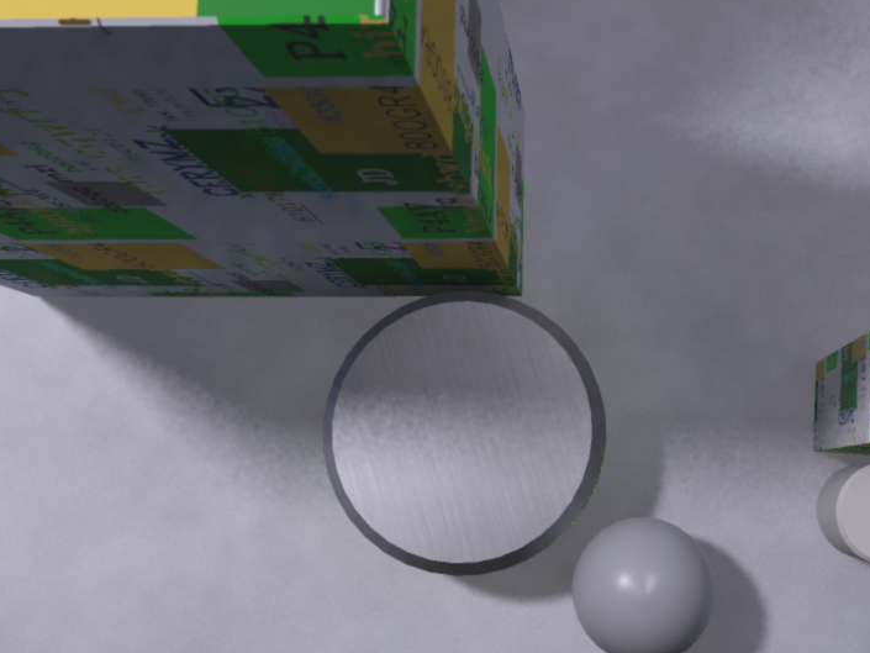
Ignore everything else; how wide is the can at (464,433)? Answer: 8.3 cm
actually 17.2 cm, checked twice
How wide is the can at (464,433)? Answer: 17.2 cm
